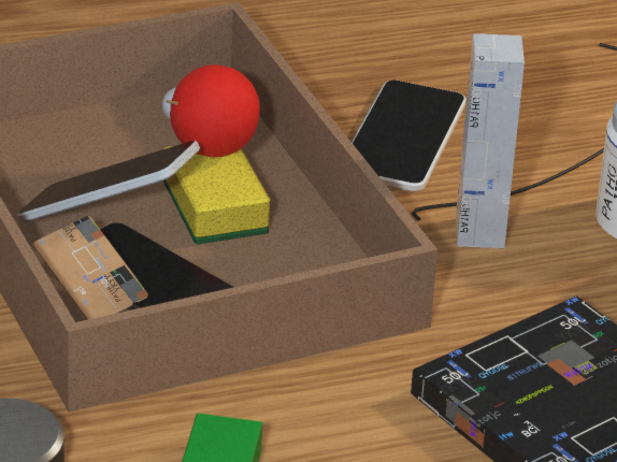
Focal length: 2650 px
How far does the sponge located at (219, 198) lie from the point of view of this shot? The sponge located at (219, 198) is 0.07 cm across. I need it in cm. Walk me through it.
0.07 cm can't be right, so I'll go by the picture.
Physical span ~ 7.0 cm
Edge pixels: (182, 218), (259, 179)
Span in the image = sqrt((259 - 182)**2 + (218 - 179)**2) = 86 px
Distance = focal length * physical span / span in the image = 2650 * 7.0 / 86 = 215.7 cm
